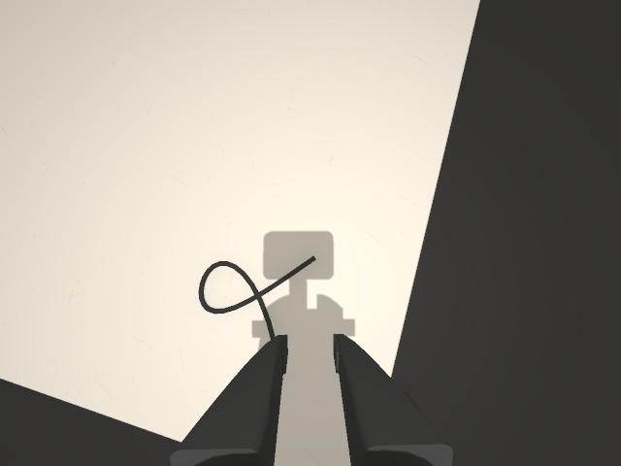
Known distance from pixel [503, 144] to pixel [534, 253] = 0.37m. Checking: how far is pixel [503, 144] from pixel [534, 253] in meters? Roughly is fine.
0.37m
